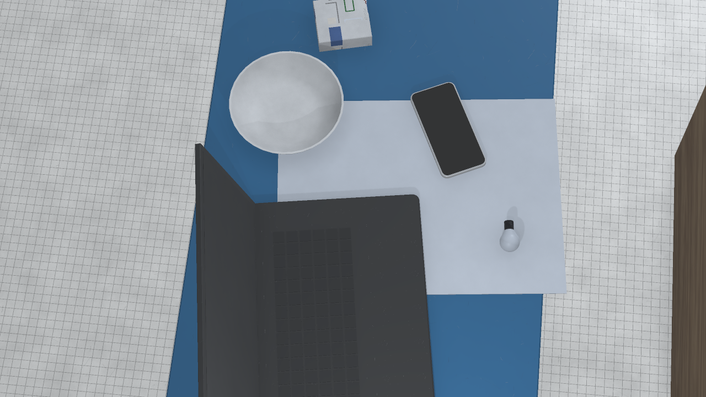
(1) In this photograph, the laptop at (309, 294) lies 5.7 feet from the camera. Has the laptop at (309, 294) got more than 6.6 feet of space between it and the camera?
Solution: no
